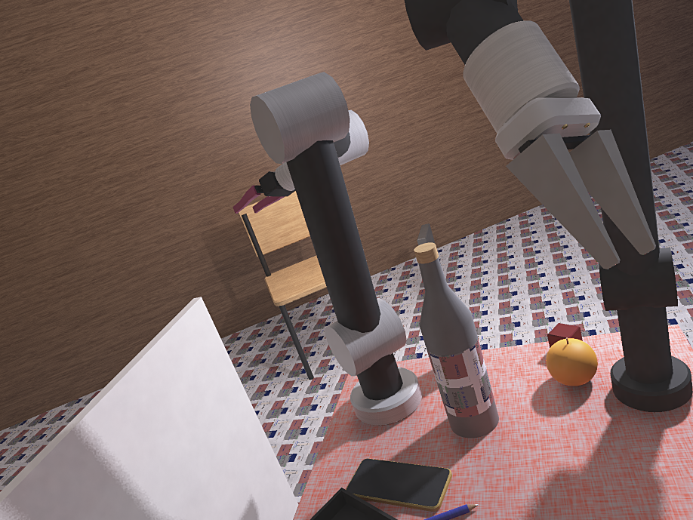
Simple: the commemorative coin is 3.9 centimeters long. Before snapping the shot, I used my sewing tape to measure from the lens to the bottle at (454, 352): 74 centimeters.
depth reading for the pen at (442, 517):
67.5 centimeters
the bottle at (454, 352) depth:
74 centimeters
